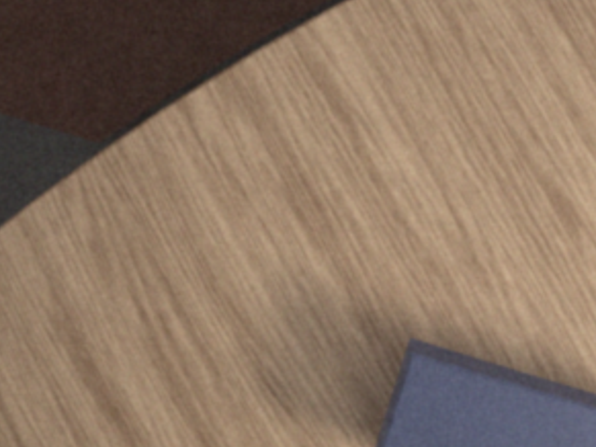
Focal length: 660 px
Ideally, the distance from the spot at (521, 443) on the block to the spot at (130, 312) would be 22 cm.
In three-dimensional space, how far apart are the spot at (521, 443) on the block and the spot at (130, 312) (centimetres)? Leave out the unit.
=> 18
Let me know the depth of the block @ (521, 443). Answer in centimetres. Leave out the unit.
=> 22.9
